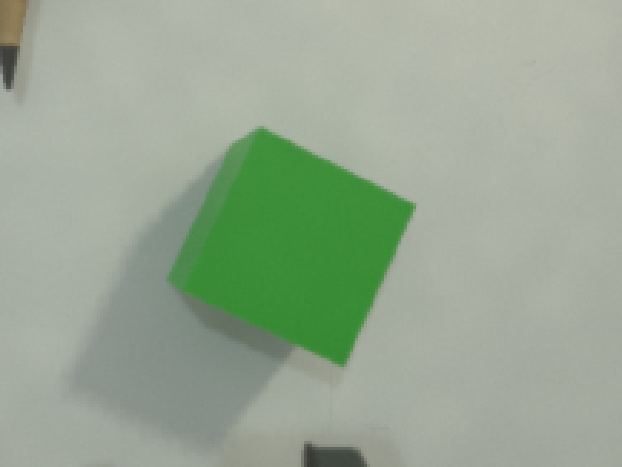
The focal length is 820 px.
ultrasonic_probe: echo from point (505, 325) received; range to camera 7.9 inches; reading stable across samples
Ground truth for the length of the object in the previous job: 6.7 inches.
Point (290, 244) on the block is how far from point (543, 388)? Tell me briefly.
Straight line: 3.3 inches.
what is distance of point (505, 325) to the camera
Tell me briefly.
From what you told me, 7.9 inches.
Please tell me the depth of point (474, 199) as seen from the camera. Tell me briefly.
That's 7.8 inches.
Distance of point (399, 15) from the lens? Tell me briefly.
Depth: 7.6 inches.
